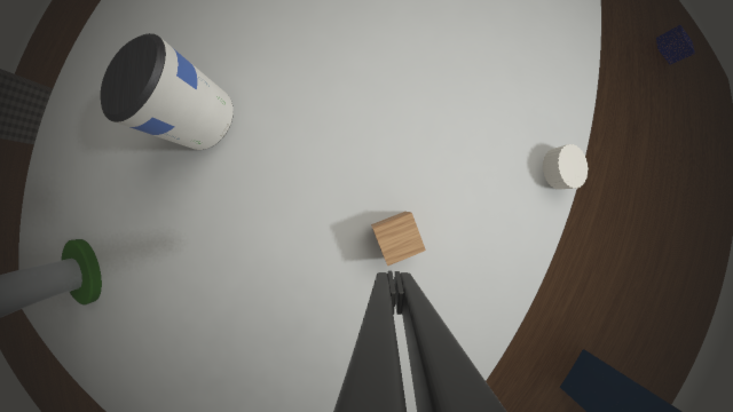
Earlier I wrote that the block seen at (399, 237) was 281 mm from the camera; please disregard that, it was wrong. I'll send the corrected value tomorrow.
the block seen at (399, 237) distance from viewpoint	215 mm
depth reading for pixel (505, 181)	251 mm
